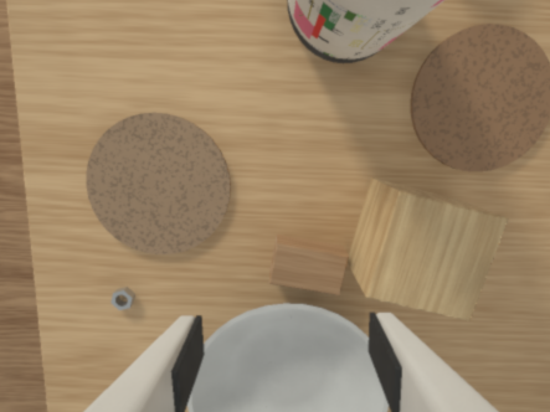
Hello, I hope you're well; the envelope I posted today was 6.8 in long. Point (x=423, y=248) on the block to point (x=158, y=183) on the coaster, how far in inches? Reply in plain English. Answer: The vector from point (x=423, y=248) on the block to point (x=158, y=183) on the coaster has a length of 6.4 in.
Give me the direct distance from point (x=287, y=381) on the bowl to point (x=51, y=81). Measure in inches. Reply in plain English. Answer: A string stretched from point (x=287, y=381) on the bowl to point (x=51, y=81) would measure 9.8 in.
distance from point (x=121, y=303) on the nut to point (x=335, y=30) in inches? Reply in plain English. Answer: The direct distance between point (x=121, y=303) on the nut and point (x=335, y=30) works out to 8.4 in.
